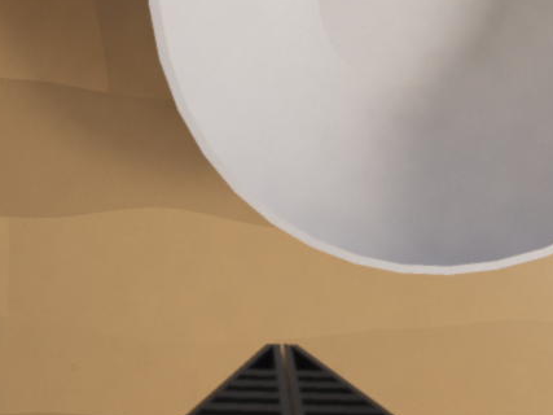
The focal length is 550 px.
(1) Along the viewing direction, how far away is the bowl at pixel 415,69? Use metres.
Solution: About 0.22 metres from the camera.
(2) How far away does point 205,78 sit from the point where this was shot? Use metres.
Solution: 0.18 metres from the camera.
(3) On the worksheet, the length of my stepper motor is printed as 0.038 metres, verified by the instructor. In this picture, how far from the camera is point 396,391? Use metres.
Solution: Maybe 0.278 metres.
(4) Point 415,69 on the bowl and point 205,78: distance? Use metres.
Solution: About 0.088 metres, straight-line.
